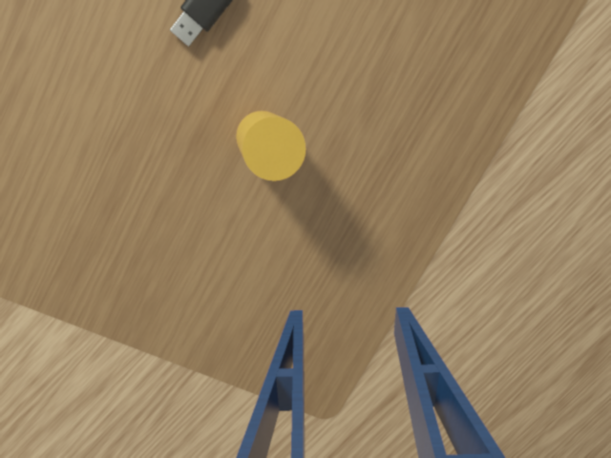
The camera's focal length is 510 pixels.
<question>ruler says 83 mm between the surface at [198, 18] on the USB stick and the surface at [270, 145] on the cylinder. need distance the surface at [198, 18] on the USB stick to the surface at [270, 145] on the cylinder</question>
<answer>It comes to 83 mm.</answer>
